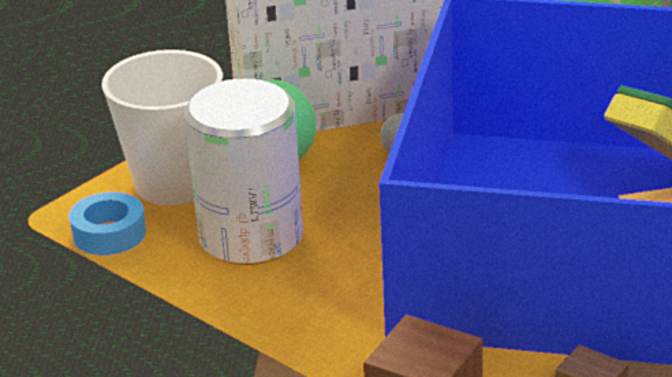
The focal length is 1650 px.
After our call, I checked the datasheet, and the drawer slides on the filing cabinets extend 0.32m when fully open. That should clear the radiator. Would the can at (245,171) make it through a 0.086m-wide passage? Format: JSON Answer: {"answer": true}
